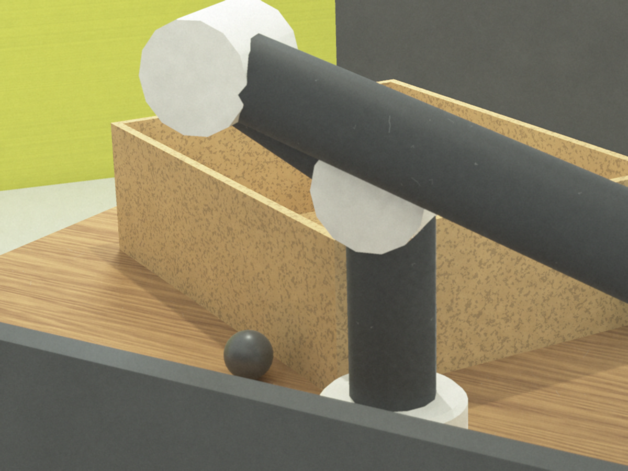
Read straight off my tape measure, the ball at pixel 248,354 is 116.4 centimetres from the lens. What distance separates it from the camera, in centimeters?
116.4 cm

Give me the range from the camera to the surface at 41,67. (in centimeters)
approx. 434.8 cm

